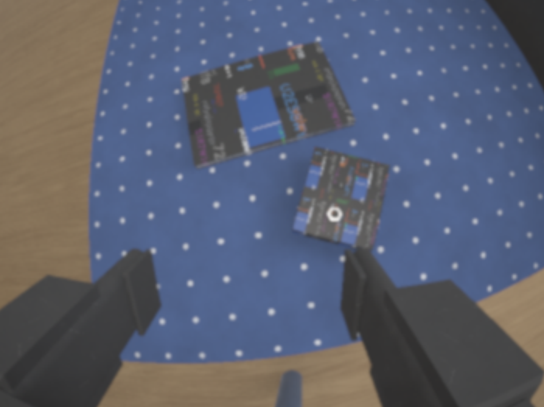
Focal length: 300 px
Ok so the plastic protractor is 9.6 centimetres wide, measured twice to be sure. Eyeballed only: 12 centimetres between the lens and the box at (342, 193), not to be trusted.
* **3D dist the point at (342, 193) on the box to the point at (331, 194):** 1.2 centimetres
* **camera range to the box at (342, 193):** 30.4 centimetres
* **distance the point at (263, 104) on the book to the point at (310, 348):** 29.7 centimetres
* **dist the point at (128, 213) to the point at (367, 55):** 39.9 centimetres
